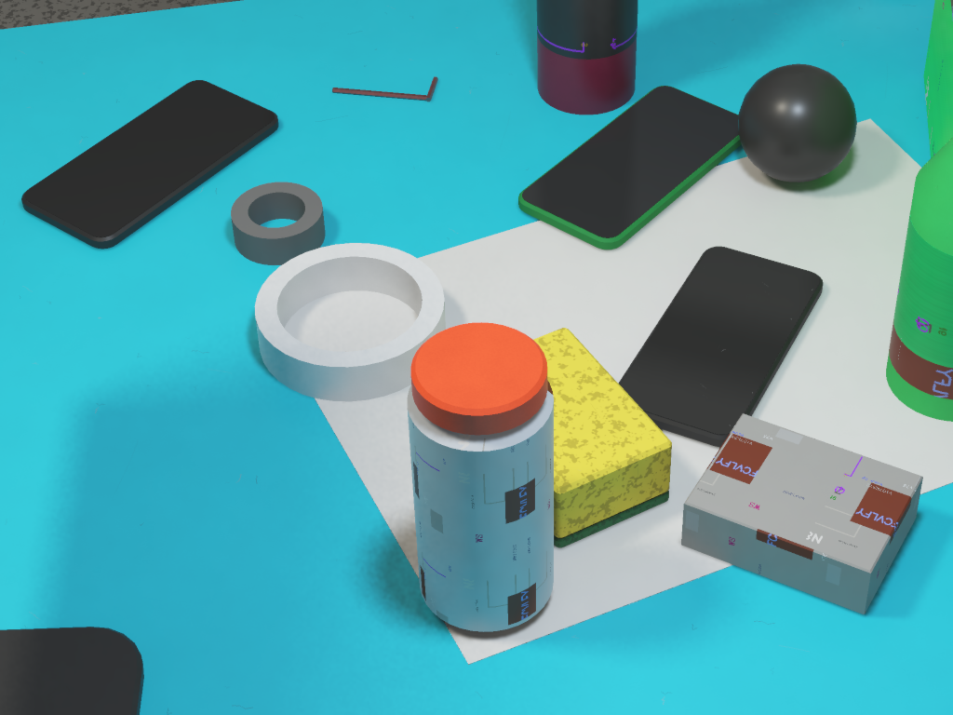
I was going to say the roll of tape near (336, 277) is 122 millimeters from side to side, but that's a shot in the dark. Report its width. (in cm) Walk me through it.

Depth ≈ 101.9 cm
Edges: (256, 322), (445, 322)
Size in pixels = 445 − 256 = 189 px
Focal length ≈ 1970 px
True size = depth × size in pixels ÷ focal length = 101.9 × 189 ÷ 1970 = 9.8 cm
